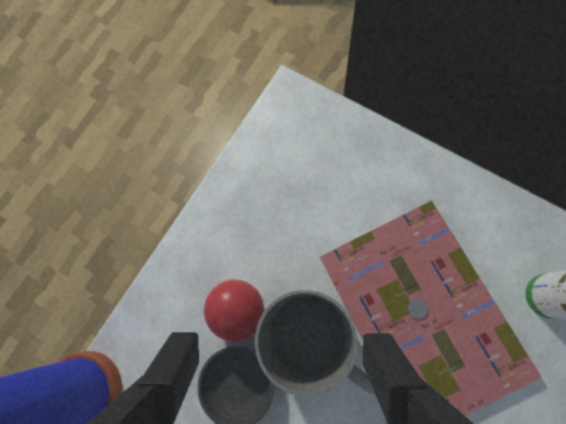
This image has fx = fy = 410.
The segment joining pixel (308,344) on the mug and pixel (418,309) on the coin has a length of 127 mm.
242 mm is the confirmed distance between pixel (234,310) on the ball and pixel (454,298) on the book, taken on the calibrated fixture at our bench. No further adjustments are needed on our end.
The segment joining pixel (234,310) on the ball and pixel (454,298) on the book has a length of 242 mm.
